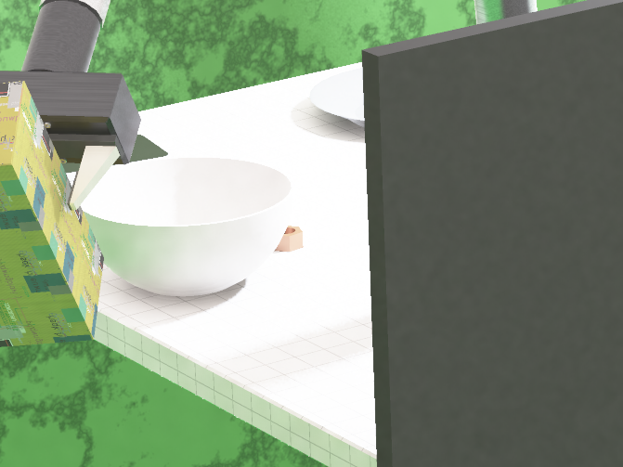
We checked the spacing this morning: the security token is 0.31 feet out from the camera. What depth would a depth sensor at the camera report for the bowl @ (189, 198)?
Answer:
roughly 10.9 feet
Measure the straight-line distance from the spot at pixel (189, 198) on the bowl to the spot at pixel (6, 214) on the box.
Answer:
roughly 1.9 feet
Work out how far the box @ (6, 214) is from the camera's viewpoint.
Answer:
roughly 9 feet
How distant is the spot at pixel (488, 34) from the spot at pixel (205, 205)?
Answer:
roughly 1.8 feet
